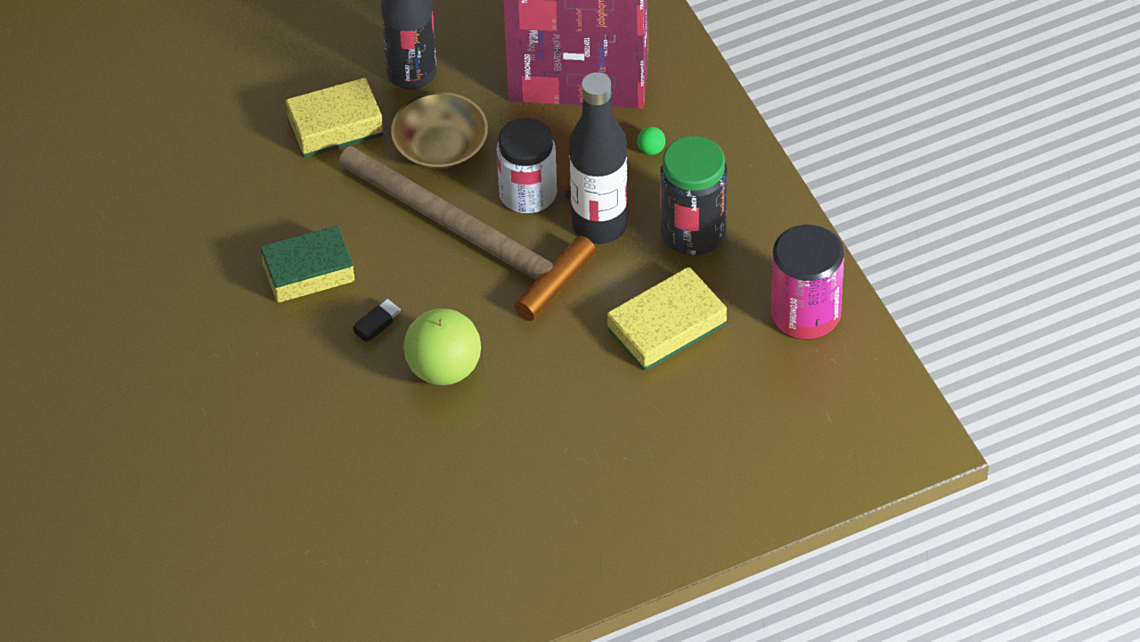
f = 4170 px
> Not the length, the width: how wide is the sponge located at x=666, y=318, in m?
Roughly 0.07 metres.
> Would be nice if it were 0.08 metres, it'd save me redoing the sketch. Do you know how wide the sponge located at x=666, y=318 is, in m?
Just about 0.07 metres.
